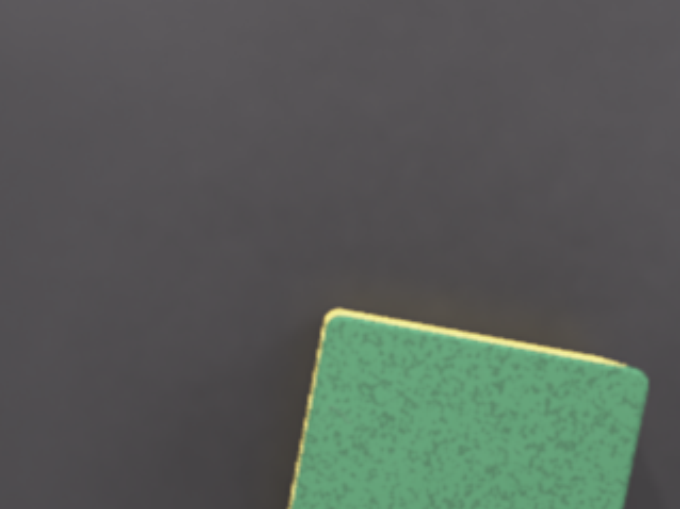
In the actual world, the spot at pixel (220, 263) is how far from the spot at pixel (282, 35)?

2.1 inches

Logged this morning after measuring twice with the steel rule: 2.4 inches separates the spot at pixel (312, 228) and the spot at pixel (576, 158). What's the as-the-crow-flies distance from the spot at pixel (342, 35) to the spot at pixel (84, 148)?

2.5 inches

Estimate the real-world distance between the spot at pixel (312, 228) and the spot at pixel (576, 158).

2.4 inches

